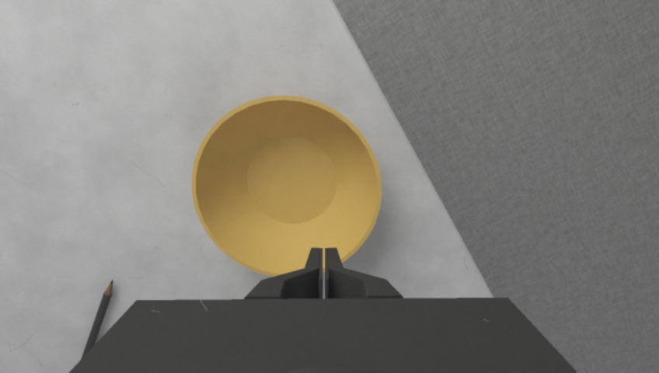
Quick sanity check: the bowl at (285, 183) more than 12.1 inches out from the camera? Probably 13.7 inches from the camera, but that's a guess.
Nope
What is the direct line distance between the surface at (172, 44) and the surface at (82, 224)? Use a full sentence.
Between the surface at (172, 44) and the surface at (82, 224), the distance is 6.7 inches.
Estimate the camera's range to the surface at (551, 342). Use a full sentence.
Relative to the camera, the surface at (551, 342) sits at a depth of 41.8 inches.
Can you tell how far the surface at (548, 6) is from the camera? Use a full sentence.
The distance from the camera to the surface at (548, 6) is 31.4 inches.
